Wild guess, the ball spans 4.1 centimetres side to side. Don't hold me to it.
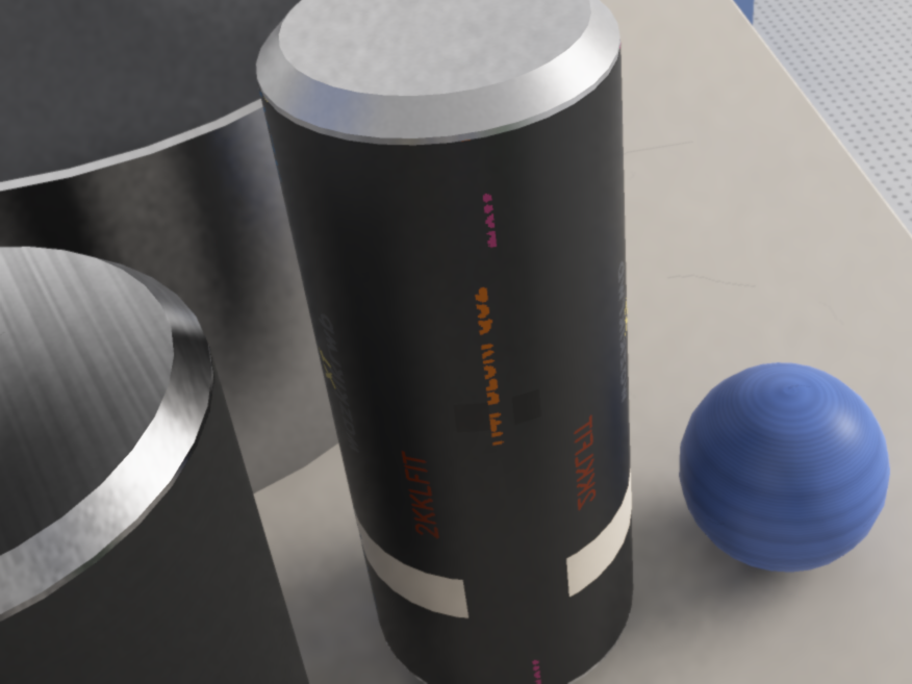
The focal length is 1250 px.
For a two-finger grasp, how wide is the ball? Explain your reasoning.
Depth ≈ 25.0 cm
Opposite edges: (692, 514), (877, 421)
Span in pixels = √((877 − 692)² + (514 − 421)²) = 207 px
Actual span = depth × span in pixels / focal length = 25.0 × 207 / 1250 = 4.1 cm
